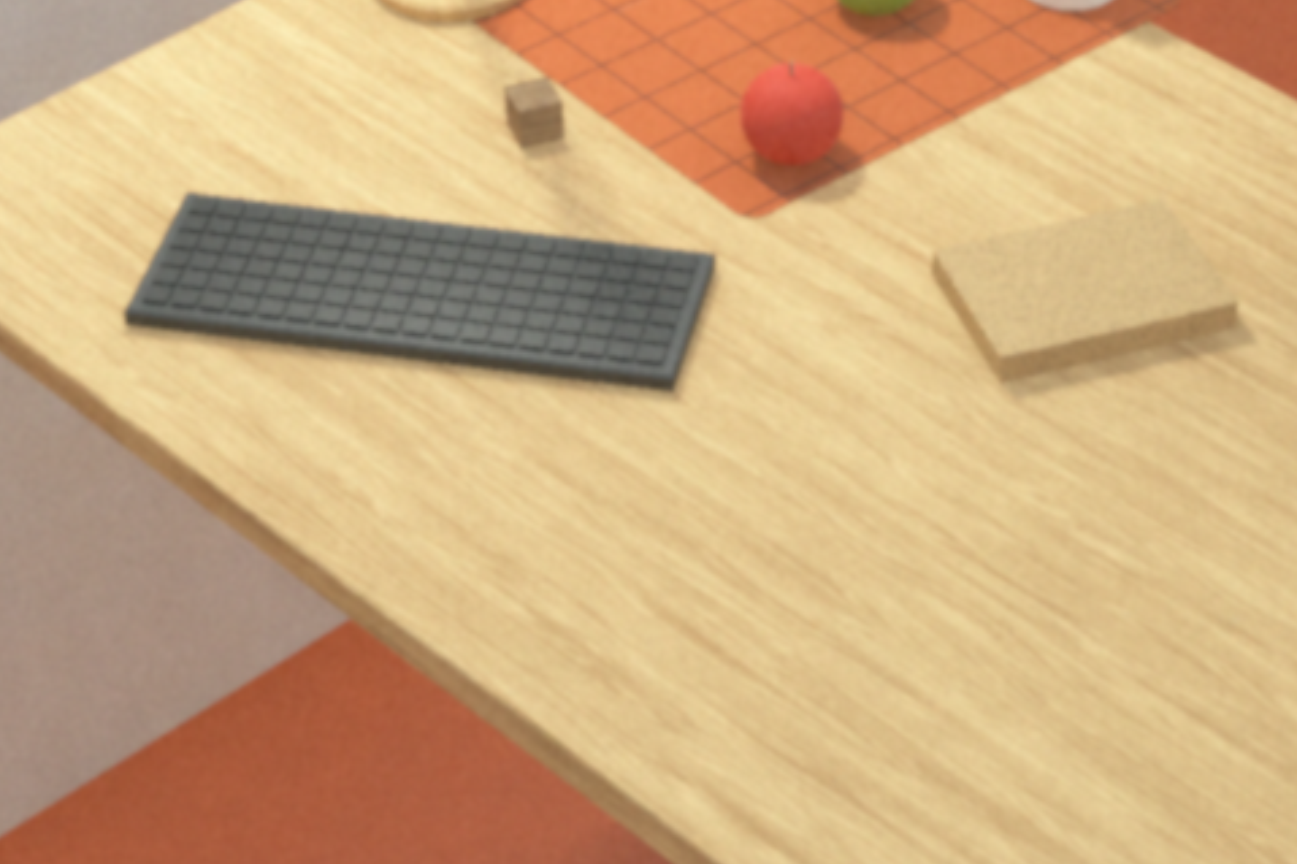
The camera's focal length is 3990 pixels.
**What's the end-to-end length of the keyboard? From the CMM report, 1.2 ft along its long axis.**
1.2 ft

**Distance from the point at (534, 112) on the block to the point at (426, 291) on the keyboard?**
Approx. 0.6 ft

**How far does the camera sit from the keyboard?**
Approx. 8.6 ft

